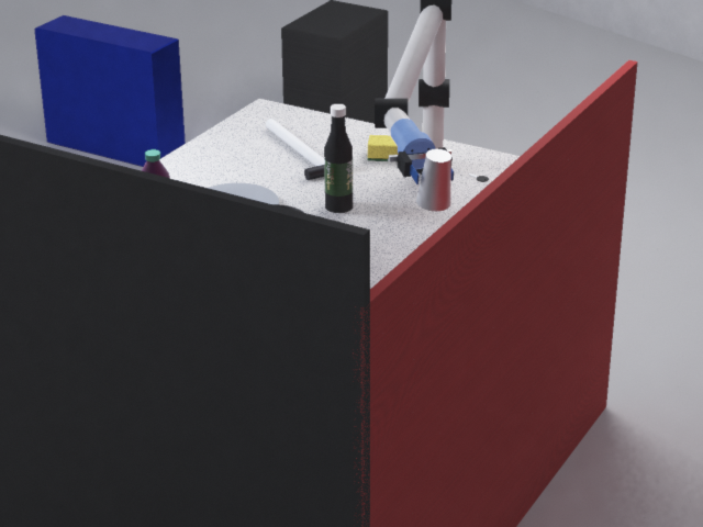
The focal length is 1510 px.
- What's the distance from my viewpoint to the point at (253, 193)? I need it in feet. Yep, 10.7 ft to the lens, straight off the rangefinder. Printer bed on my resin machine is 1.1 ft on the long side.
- 10.7 ft.
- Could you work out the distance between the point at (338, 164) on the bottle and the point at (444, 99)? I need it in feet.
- 1 ft.
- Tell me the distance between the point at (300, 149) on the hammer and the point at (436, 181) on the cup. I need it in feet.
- 2.2 ft.
